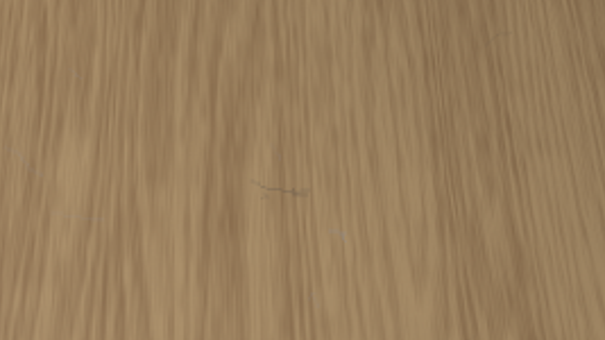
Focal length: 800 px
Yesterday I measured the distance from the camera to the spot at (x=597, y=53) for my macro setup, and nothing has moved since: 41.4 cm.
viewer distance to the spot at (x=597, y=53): 41.4 cm.
